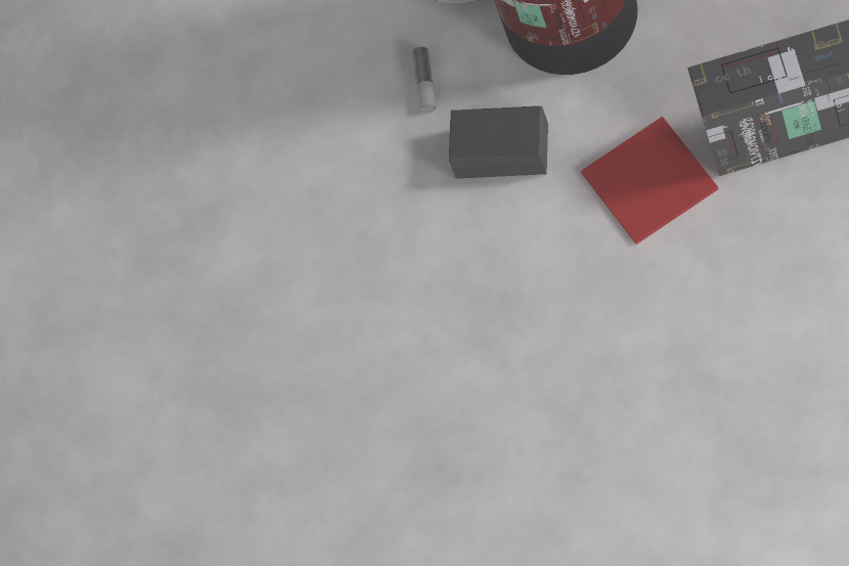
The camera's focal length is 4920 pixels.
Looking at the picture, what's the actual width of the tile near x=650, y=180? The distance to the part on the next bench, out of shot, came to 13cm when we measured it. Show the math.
Distance from the camera ≈ 312.8 cm
Endpoints: (609, 207), (690, 152)
Span in the image = √((690 - 609)² + (207 - 152)²) = 98 px
Physical span = distance from the camera · span in the image / focal length = 312.8 · 98 / 4920 = 6.2 cm
